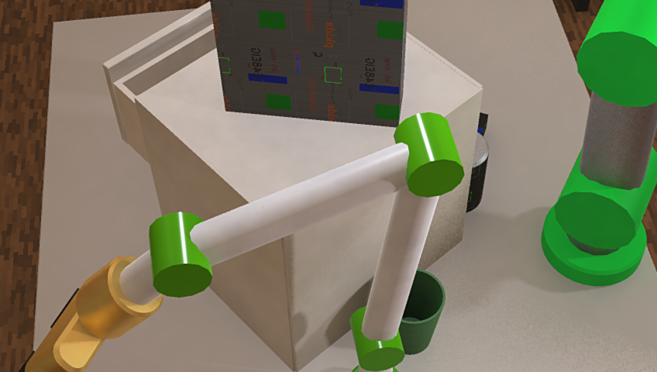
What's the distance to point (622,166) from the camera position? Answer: 126.7 cm.
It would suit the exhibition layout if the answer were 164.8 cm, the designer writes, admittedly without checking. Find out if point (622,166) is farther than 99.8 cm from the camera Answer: Yes.
